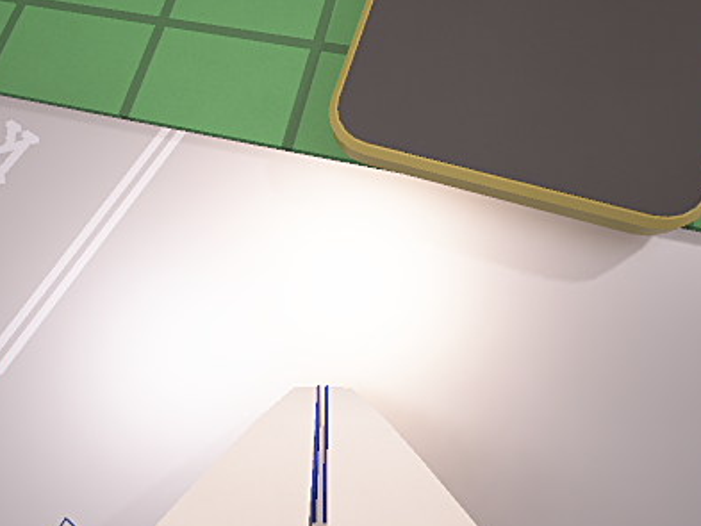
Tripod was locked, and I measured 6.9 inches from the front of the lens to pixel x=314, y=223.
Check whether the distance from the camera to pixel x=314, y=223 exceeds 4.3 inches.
yes
